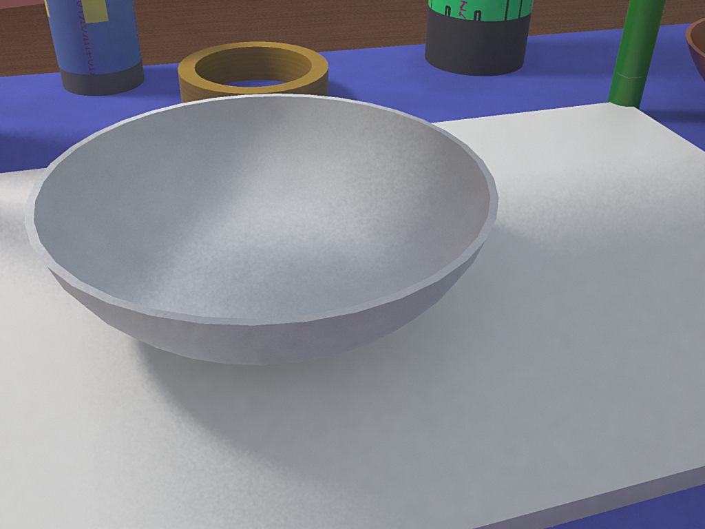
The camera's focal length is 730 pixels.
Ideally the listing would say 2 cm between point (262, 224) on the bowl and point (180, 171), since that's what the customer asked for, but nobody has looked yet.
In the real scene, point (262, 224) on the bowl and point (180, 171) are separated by 4 cm, point to point.
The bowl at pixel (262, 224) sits 33 cm from the camera.
